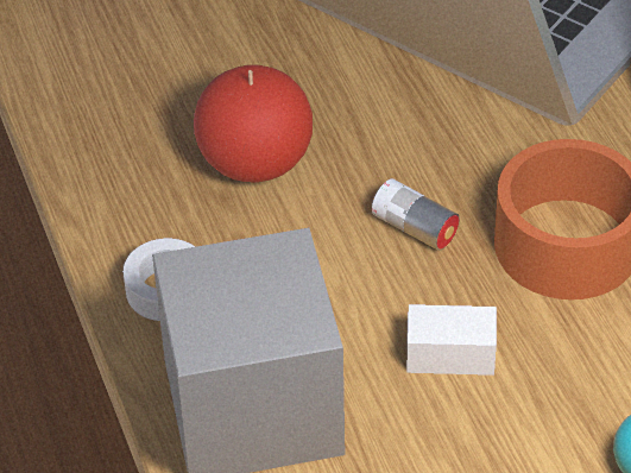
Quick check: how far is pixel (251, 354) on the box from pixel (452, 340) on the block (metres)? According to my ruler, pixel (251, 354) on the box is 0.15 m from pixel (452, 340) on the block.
0.15
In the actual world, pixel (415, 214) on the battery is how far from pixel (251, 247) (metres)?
0.156
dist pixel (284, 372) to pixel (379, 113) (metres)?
0.307
